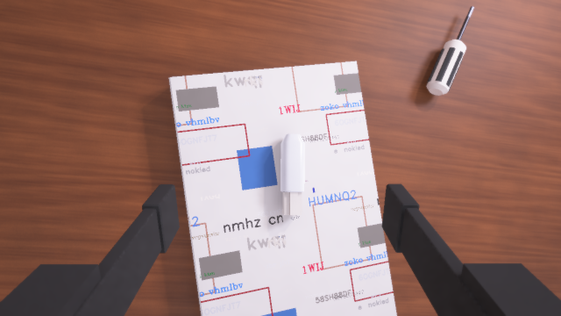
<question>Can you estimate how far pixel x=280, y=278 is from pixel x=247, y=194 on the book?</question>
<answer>6 cm</answer>
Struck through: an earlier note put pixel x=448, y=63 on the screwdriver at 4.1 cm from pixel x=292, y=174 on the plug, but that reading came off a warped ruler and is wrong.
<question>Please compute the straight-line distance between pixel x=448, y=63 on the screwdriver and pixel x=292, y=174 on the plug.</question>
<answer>15.7 cm</answer>
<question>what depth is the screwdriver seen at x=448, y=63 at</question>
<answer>26.5 cm</answer>
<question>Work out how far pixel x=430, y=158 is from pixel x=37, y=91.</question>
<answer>29.1 cm</answer>
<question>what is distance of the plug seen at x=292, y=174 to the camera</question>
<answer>21.9 cm</answer>
